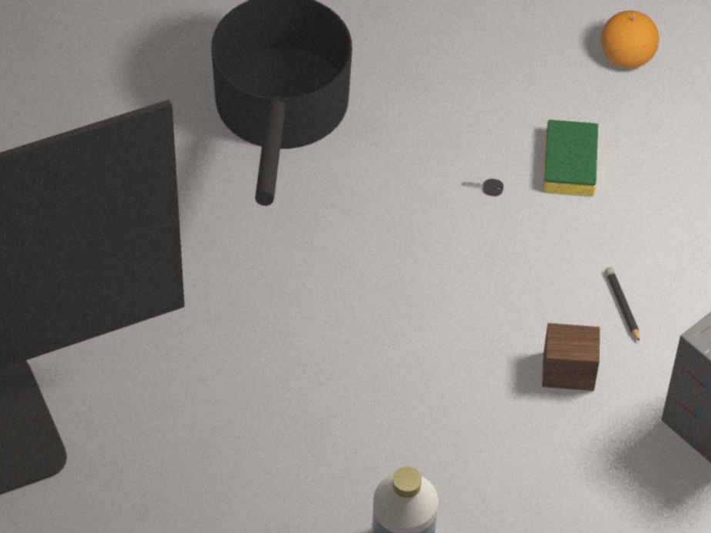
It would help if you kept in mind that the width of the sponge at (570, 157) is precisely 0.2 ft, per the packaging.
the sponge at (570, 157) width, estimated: 0.2 ft
